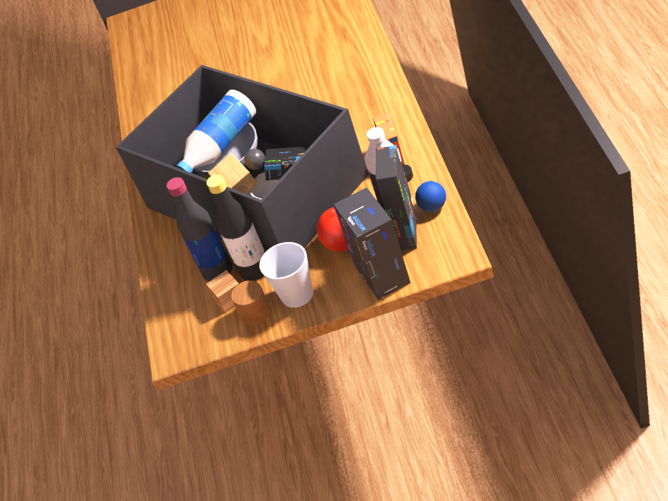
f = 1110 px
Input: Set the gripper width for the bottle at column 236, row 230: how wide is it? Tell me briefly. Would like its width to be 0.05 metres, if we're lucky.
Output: Maybe 0.06 metres.
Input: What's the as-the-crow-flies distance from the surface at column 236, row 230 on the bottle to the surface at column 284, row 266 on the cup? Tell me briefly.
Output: Estimated: 0.11 metres.
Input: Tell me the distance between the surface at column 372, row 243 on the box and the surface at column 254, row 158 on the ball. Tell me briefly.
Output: Around 0.35 metres.
